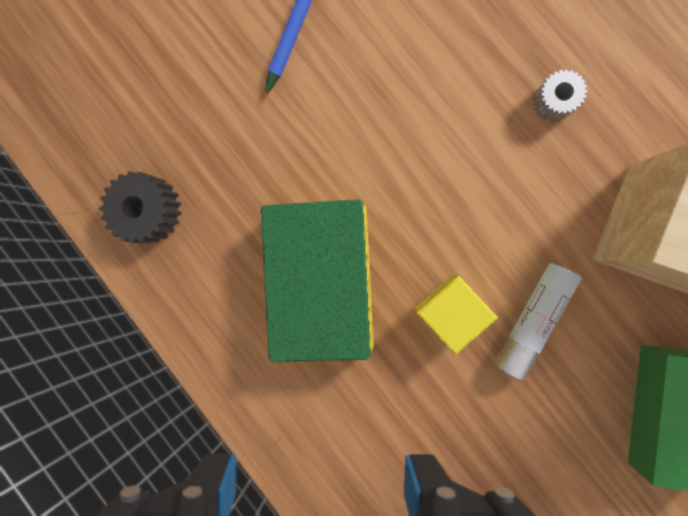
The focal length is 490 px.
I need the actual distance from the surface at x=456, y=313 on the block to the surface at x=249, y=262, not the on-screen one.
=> around 12.8 cm
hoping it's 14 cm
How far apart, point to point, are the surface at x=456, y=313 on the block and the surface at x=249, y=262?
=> around 12.8 cm
